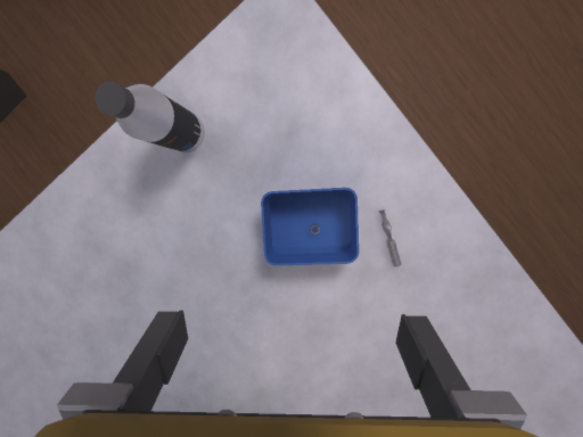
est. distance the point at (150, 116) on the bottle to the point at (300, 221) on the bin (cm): 22.4
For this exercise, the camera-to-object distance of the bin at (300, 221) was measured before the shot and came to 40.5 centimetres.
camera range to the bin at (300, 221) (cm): 40.5
